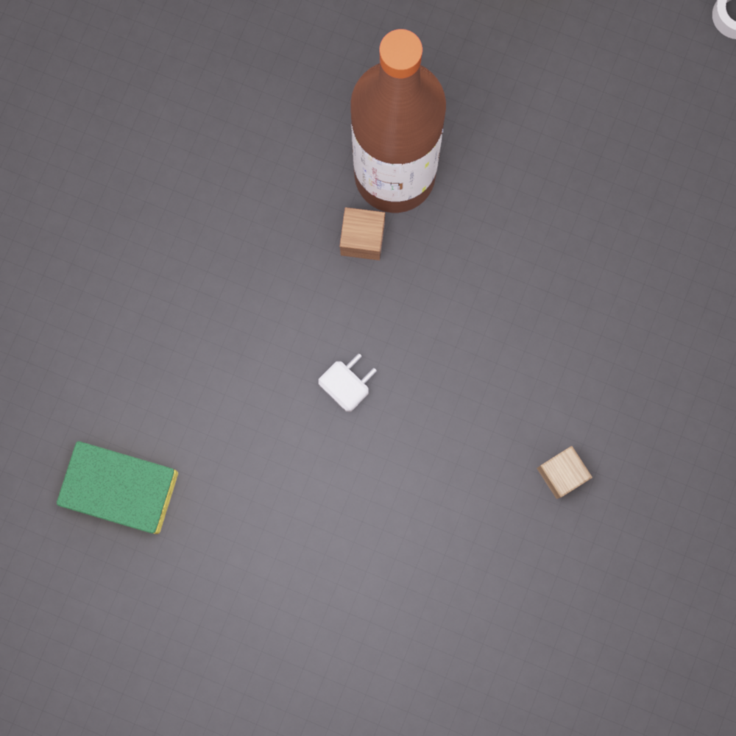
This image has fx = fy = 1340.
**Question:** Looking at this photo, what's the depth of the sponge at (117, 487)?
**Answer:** 118 centimetres

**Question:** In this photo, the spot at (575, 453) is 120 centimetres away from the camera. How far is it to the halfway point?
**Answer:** 60 centimetres

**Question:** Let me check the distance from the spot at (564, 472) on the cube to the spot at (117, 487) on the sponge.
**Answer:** 40 centimetres

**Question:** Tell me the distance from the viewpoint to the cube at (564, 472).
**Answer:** 119.7 centimetres

